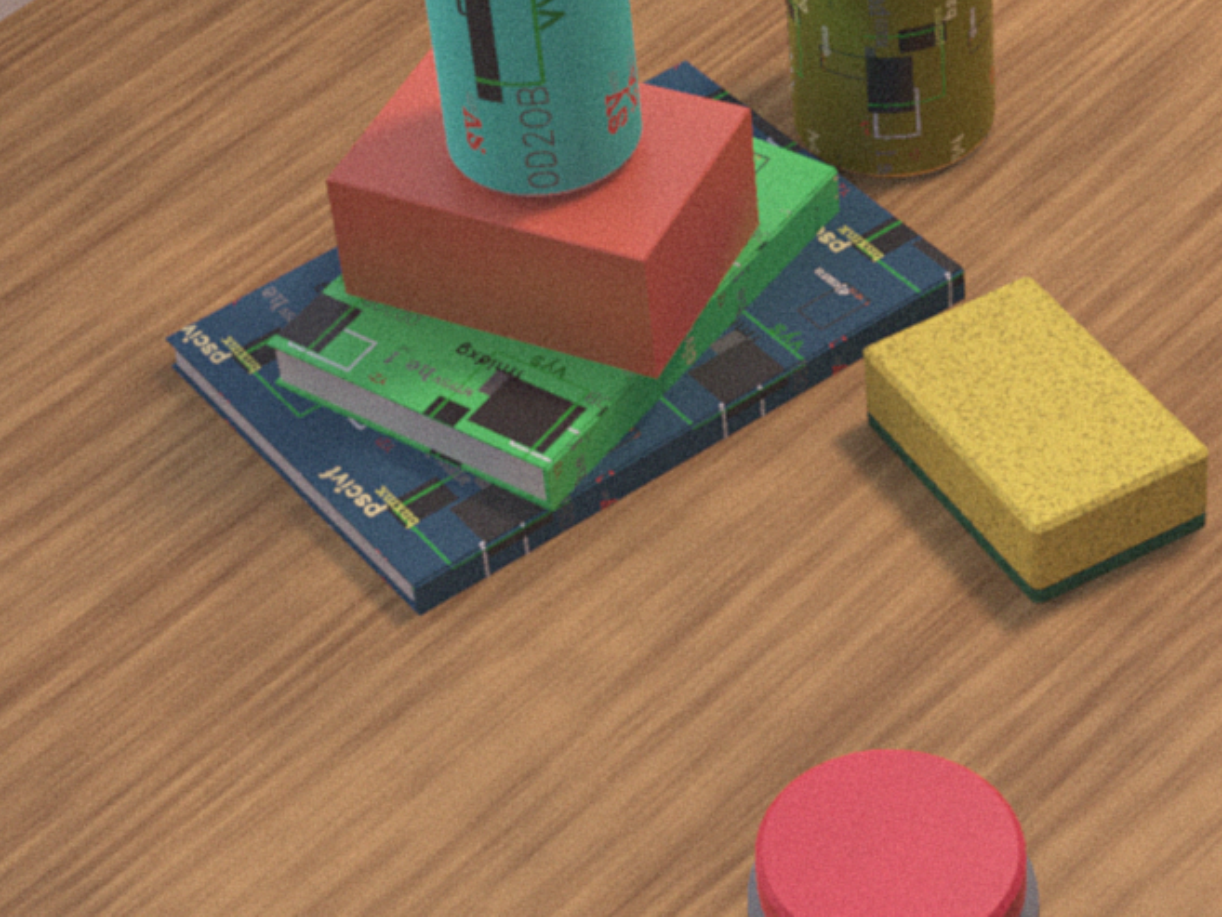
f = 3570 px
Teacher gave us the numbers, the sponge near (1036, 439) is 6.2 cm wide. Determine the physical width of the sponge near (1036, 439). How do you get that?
Real span = 6.2 cm, as given
So the width is 6.2 cm.
